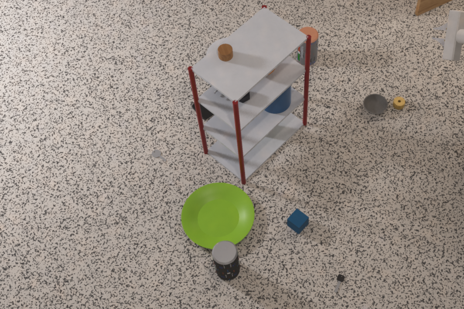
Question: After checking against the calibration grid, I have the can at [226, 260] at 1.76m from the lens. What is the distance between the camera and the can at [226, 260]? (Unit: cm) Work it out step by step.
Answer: Depth: about 176.0 cm (given)
So the depth is 176.0 cm.
